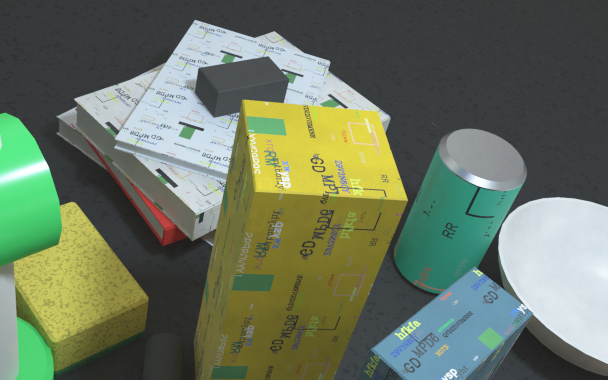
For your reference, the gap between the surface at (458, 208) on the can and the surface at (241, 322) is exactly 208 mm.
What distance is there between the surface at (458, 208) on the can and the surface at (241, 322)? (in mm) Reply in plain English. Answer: The vector from the surface at (458, 208) on the can to the surface at (241, 322) has a length of 208 mm.
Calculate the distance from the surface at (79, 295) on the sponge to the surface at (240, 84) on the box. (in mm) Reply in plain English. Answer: The 3D distance between the surface at (79, 295) on the sponge and the surface at (240, 84) on the box comes to 204 mm.
